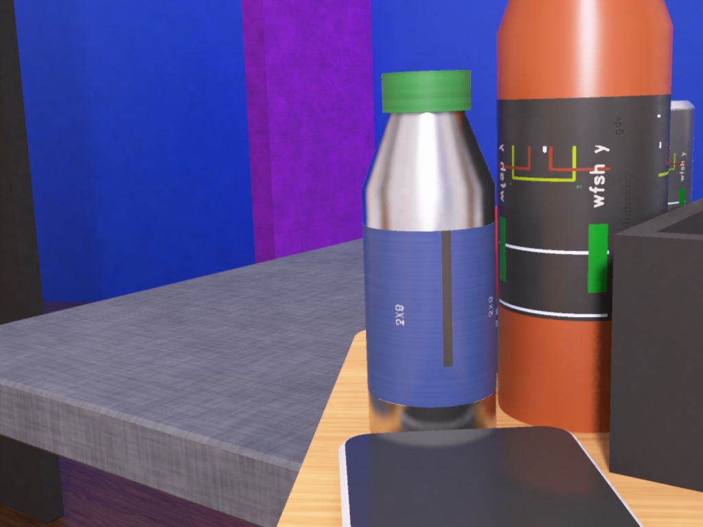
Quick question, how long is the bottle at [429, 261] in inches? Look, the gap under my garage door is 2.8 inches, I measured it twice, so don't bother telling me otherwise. 4.7
